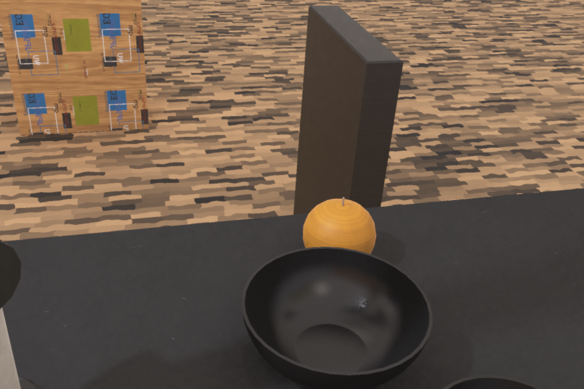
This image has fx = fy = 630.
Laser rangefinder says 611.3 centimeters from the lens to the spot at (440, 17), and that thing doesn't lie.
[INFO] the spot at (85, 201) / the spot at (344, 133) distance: 141 centimeters
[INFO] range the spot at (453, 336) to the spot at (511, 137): 320.3 centimeters
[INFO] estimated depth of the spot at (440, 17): 611.3 centimeters
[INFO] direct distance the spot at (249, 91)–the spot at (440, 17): 275.2 centimeters
